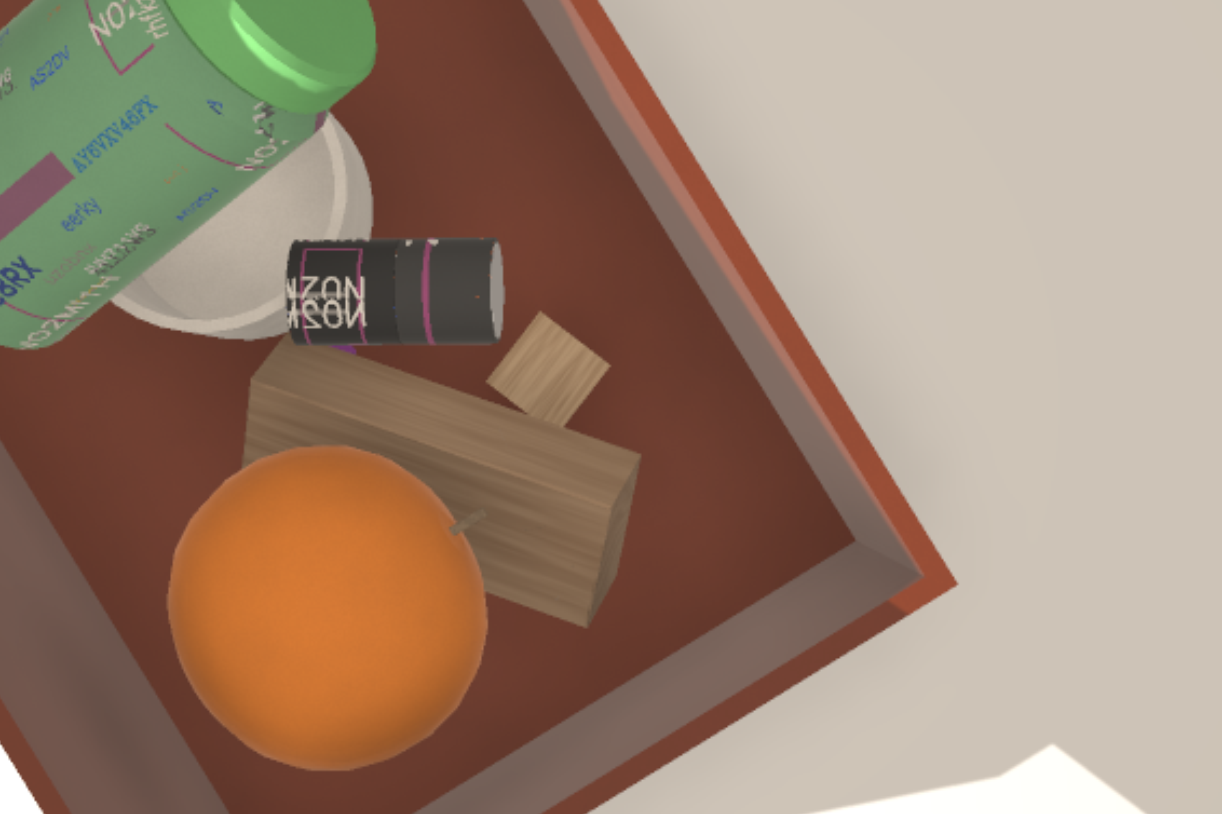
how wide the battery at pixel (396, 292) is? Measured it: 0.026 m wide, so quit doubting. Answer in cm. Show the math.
True size ≈ 2.6 cm (as stated)
Answer: 2.6 cm
